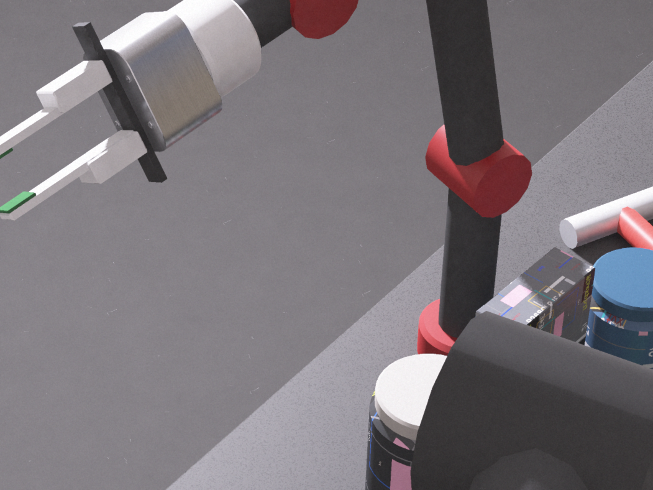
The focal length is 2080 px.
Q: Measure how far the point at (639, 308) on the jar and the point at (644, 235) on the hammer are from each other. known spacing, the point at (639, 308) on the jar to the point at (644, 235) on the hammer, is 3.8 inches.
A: 3.8 inches
